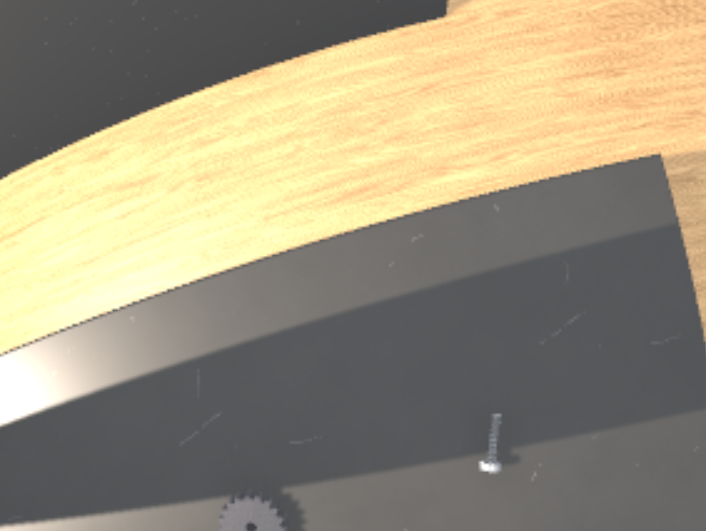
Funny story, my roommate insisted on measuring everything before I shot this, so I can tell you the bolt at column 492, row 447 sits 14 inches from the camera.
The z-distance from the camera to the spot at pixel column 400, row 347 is 14.5 inches.
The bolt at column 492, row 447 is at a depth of 14 inches.
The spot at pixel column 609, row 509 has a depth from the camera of 14 inches.
